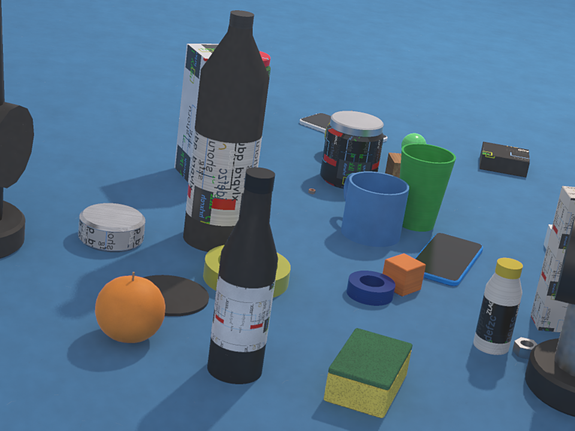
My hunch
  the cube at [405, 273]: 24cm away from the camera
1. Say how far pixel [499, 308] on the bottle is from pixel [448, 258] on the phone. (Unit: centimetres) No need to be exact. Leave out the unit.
25
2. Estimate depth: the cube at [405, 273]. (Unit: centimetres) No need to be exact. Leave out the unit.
146
